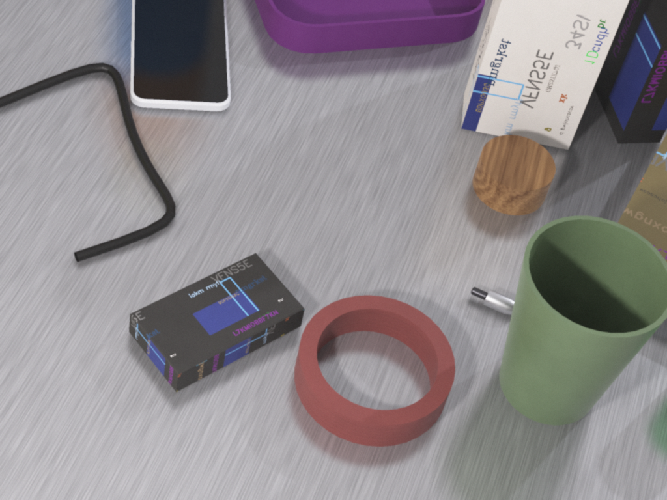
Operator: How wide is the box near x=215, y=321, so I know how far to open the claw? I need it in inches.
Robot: about 2.2 inches
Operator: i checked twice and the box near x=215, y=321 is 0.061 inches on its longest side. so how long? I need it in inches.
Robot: I think there's been a mix-up: it looks like 3.9 inches, not 0.061 inches.
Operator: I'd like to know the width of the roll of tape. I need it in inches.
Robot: about 3.8 inches
